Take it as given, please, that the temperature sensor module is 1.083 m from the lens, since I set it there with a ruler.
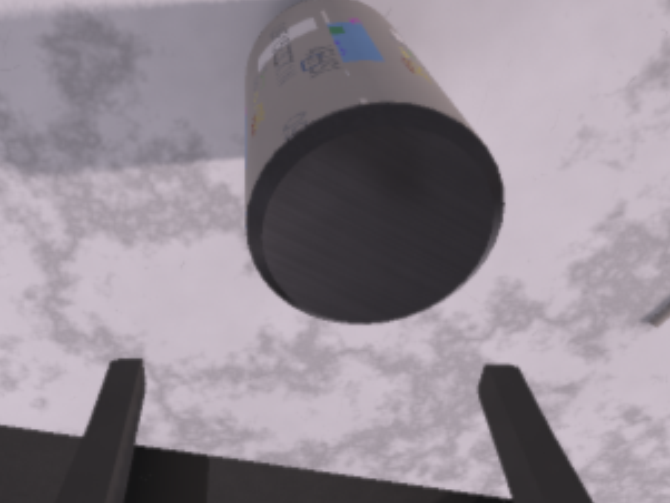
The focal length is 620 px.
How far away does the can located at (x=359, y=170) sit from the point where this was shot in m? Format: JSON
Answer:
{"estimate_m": 0.147}
